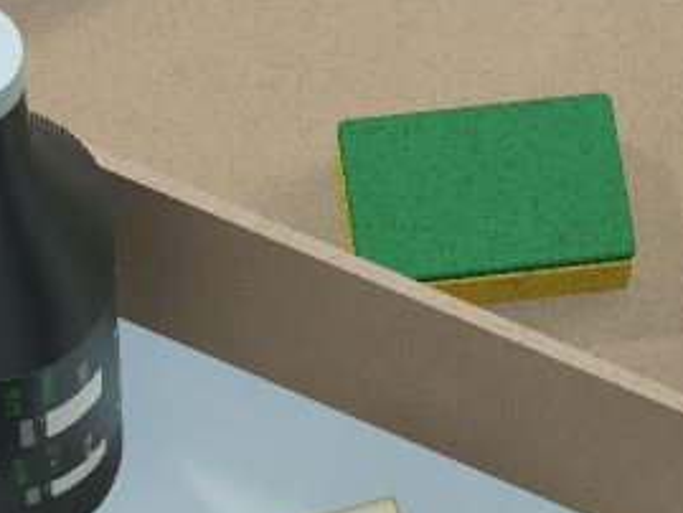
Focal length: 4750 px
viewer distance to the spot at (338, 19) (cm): 166
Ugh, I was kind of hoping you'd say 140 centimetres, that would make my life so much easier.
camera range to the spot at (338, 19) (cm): 166
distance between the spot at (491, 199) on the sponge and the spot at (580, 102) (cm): 5
